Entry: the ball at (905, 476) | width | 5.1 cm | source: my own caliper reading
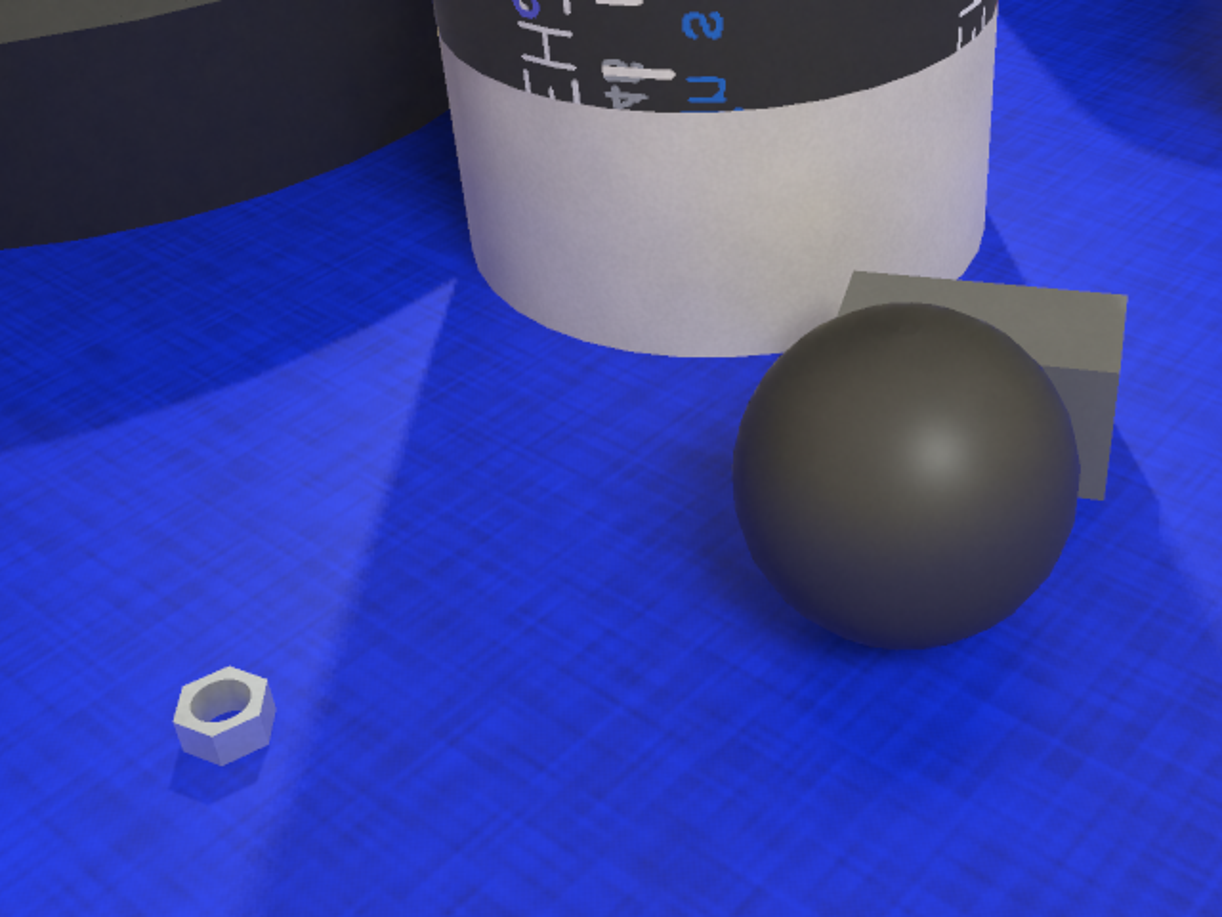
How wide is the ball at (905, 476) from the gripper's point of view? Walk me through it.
Real span: about 5.1 cm (as stated)
There's nothing to calculate: the width is 5.1 cm.
